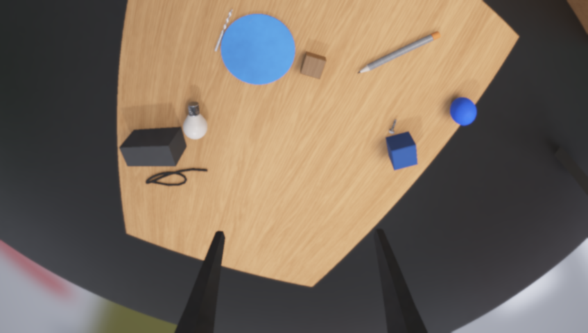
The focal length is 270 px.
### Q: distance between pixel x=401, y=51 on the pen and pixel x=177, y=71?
Around 0.31 m.

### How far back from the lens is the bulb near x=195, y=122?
0.37 m or so.

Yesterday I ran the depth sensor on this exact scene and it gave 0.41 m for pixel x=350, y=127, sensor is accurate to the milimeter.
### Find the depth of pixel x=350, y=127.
It's 0.41 m, as stated.

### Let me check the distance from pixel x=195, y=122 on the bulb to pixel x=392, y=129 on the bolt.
It comes to 0.3 m.

